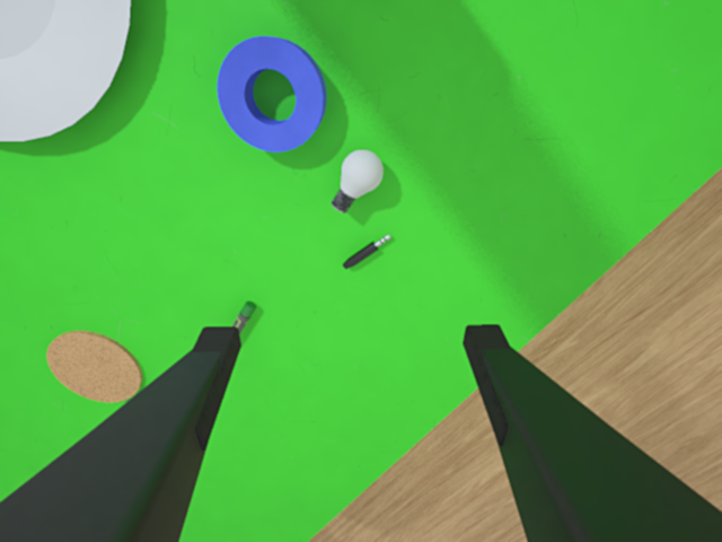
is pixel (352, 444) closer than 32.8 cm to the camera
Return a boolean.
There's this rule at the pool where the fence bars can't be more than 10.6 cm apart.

False

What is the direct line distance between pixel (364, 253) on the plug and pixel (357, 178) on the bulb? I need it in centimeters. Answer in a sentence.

That's roughly 6.7 cm.

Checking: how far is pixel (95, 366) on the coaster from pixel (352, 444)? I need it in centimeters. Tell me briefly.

Looks like 26.7 cm.

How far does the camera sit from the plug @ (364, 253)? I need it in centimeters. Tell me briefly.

Roughly 30.4 cm.

